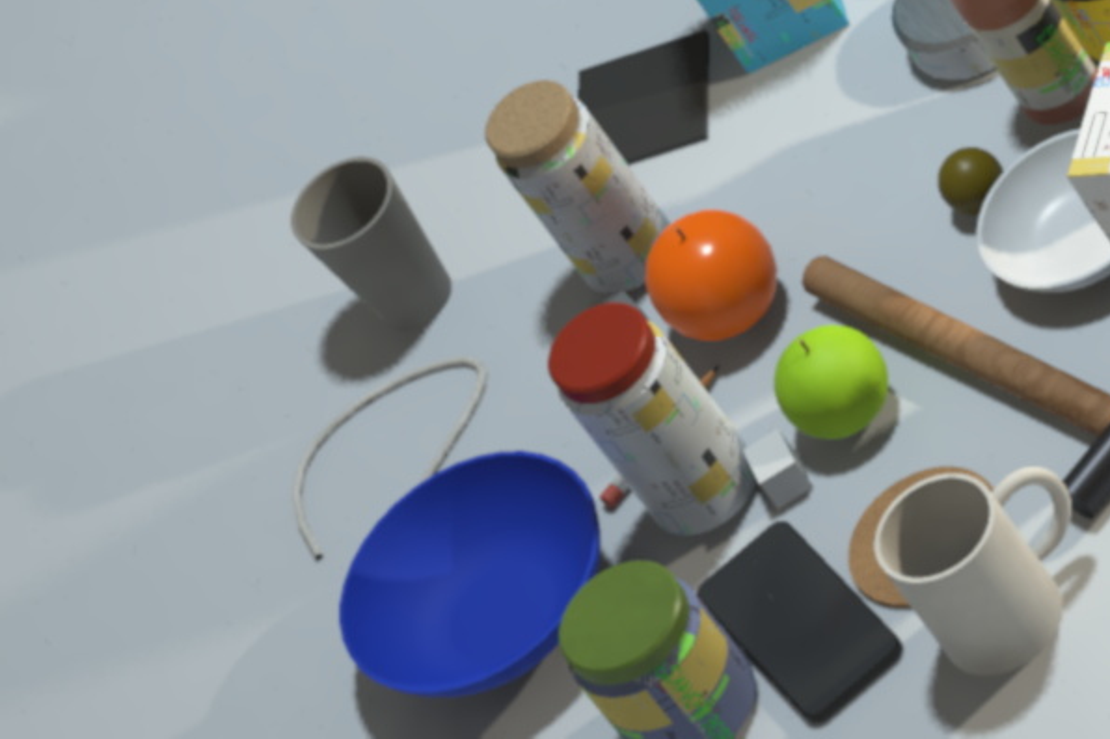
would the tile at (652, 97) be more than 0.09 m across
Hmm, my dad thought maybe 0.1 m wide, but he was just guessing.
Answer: no
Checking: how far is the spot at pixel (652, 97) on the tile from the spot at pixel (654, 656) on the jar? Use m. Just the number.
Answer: 0.52
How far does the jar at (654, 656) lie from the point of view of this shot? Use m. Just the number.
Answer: 3.79
